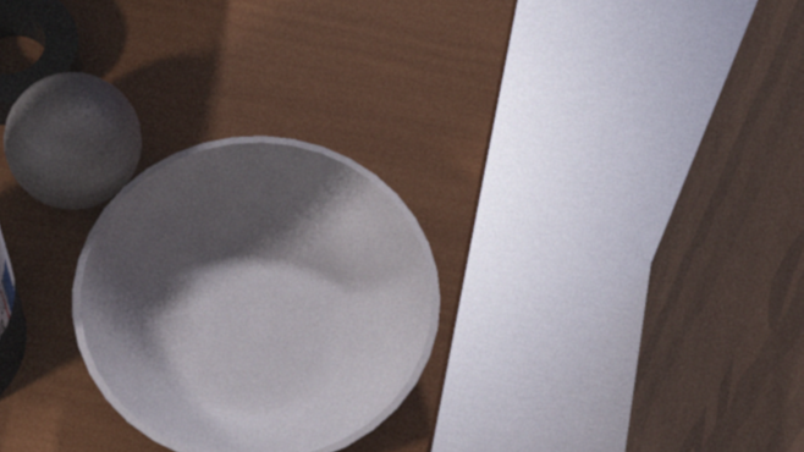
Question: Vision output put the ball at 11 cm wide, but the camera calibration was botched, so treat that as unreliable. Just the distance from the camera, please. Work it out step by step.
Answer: Real size ~ 5.4 cm
Edge pixels: (4, 141), (141, 141)
Size in the image = 141 - 4 = 137 px
Focal length ~ 1810 px
Distance from the camera = focal length * real size / size in the image = 1810 * 5.4 / 137 = 71.3 cm
